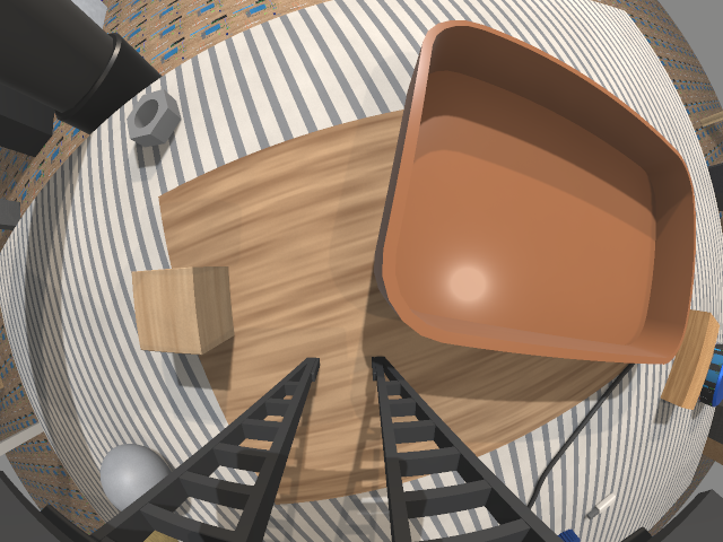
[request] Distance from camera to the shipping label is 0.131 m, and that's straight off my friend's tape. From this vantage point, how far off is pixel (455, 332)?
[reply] 0.1 m
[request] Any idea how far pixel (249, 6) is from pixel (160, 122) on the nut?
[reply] 1.255 m
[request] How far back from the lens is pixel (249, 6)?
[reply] 0.76 m
